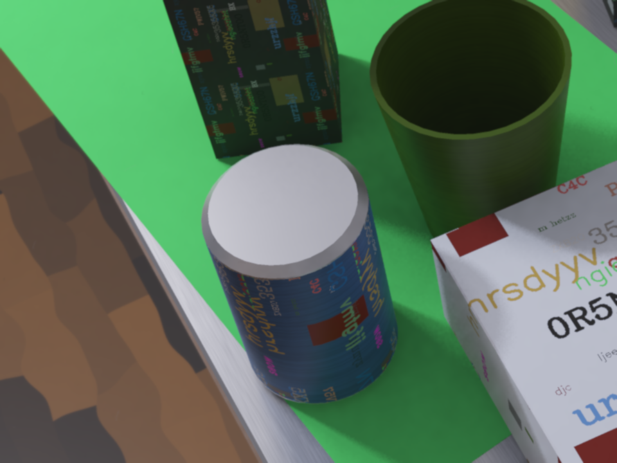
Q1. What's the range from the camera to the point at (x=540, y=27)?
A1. about 717 millimeters

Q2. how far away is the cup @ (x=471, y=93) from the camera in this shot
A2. about 767 millimeters

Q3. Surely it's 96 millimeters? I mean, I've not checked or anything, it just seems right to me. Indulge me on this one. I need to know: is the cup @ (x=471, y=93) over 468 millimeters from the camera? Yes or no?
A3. yes

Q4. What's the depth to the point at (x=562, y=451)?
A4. about 623 millimeters

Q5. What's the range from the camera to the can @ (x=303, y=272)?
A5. about 646 millimeters

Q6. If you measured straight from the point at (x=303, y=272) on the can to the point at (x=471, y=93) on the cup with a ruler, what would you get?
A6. about 170 millimeters

